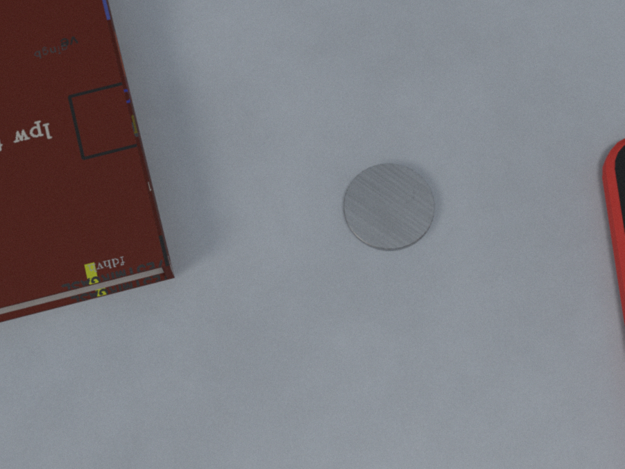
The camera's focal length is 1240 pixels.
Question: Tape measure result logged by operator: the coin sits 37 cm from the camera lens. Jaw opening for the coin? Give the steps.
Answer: Depth ≈ 37.0 cm (given)
Endpoints: (343, 207), (434, 207)
Size in pixels = 434 − 343 = 91 px
Physical size = depth × size in pixels ÷ focal length = 37.0 × 91 ÷ 1240 = 2.7 cm
